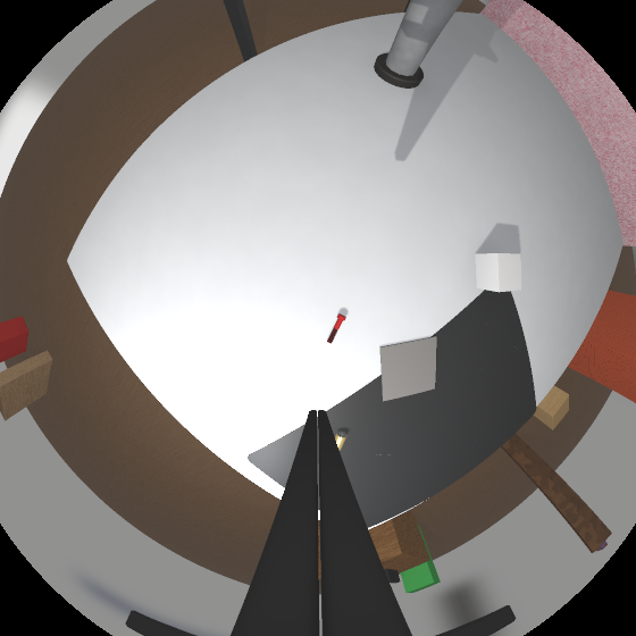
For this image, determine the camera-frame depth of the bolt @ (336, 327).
325 millimeters.

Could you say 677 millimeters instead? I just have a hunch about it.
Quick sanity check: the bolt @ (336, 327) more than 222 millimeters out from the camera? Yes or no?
Yes.

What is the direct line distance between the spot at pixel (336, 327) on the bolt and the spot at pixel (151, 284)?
303 millimeters.

